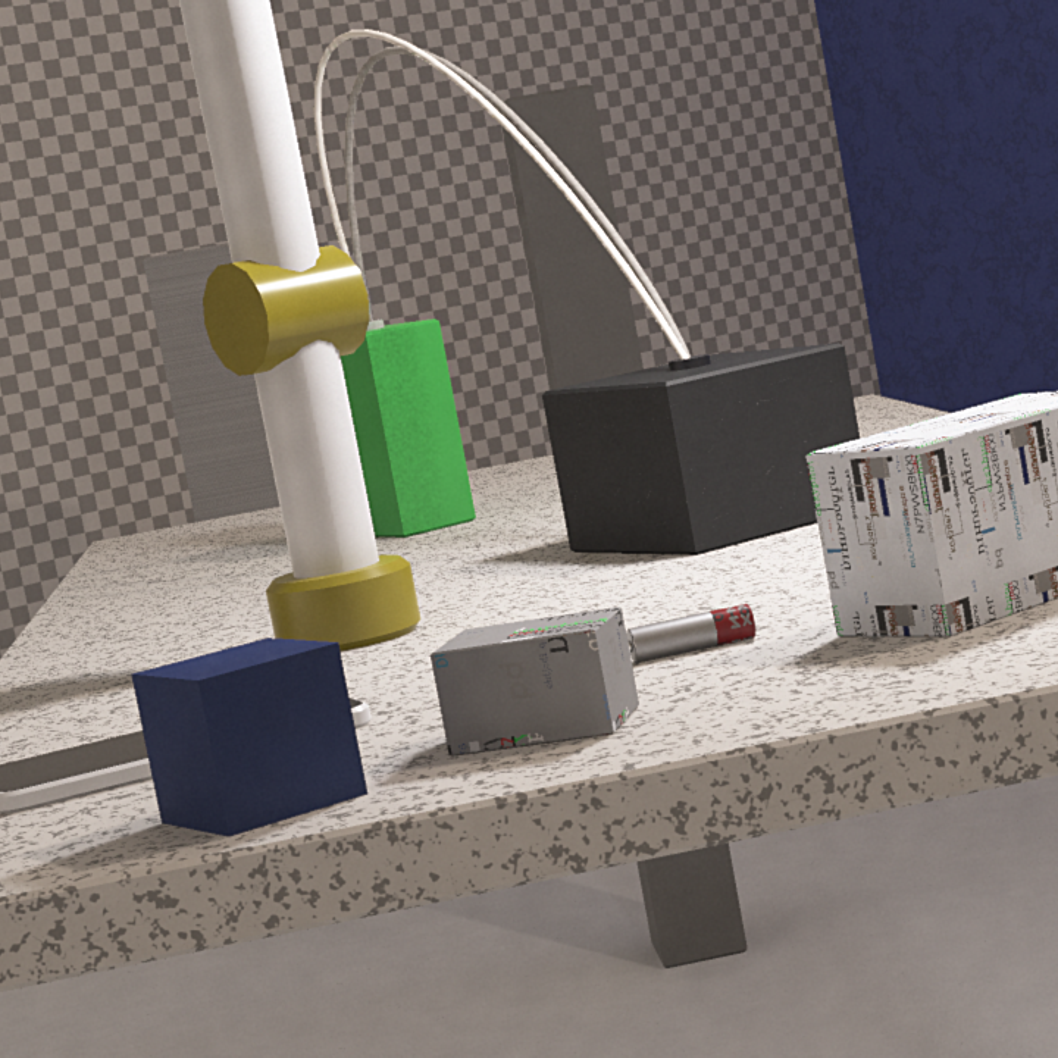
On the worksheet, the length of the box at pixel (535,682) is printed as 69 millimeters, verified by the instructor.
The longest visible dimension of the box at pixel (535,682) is 69 millimeters.
